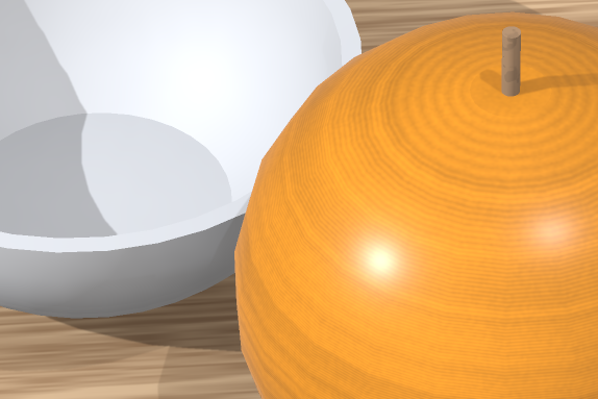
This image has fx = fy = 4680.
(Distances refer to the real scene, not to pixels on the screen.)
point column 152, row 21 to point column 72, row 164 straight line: 3 cm
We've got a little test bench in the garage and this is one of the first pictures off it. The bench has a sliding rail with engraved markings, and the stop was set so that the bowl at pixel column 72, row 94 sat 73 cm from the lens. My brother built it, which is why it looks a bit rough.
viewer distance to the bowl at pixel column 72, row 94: 73 cm
